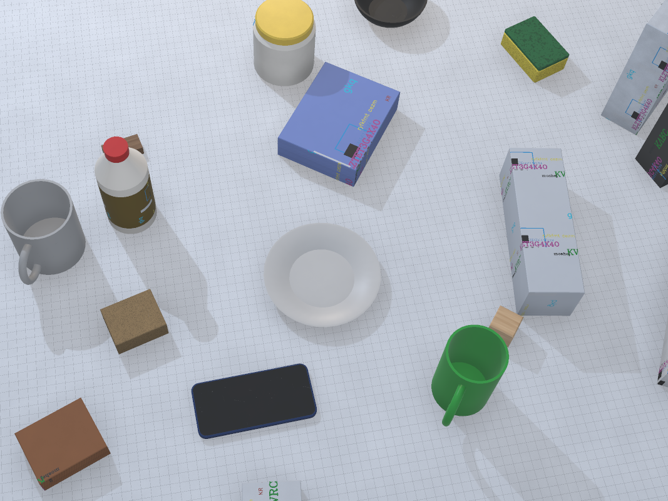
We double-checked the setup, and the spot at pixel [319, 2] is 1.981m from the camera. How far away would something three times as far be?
5.943m
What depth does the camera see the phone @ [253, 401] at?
1.542m
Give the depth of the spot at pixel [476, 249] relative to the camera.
1.715m
